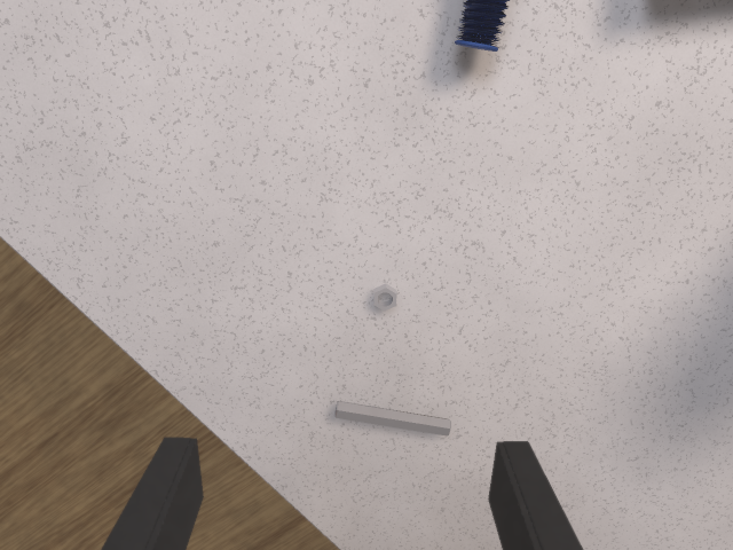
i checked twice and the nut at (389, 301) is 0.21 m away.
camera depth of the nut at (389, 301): 0.21 m.
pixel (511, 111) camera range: 0.186 m.
